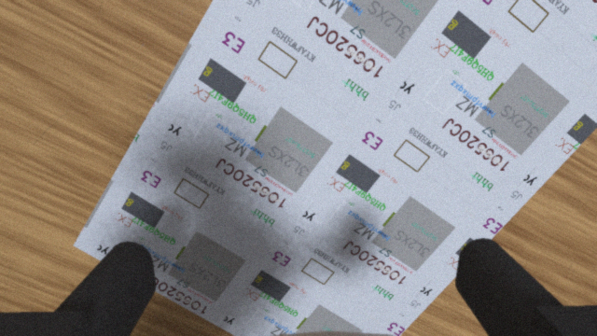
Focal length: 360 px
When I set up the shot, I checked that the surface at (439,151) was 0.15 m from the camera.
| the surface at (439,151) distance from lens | 0.15 m |
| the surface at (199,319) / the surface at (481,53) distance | 0.171 m |
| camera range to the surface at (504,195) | 0.155 m |
